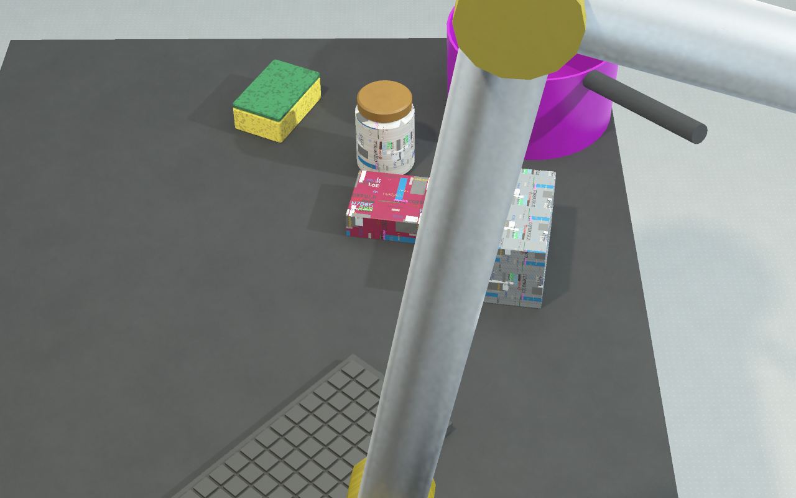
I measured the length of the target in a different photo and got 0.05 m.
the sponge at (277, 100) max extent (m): 0.1
